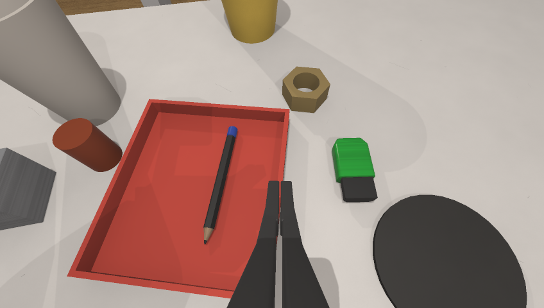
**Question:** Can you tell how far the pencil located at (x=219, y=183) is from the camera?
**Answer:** 18.5 cm

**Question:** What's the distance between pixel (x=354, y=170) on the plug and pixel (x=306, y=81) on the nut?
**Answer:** 10.4 cm

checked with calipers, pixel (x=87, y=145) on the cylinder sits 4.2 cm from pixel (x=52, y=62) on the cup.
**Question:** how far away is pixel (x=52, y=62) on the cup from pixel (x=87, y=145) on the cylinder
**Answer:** 4.2 cm

